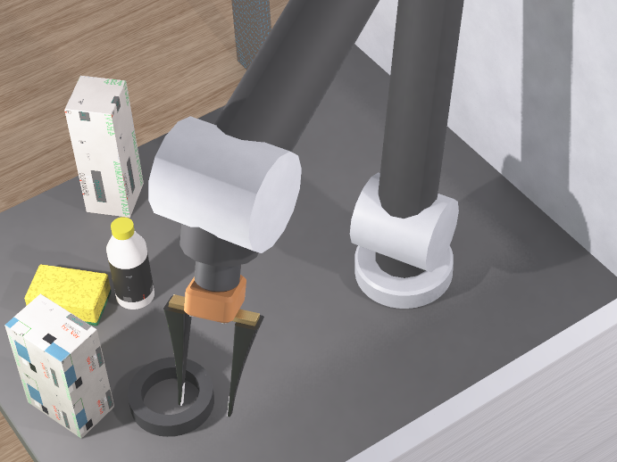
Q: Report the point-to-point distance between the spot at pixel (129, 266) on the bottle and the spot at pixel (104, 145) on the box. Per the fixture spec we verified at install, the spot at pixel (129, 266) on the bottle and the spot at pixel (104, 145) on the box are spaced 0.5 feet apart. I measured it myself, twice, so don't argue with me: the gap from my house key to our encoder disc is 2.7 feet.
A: It's 0.5 feet.
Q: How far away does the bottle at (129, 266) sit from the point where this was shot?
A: Depth: 5.2 feet.
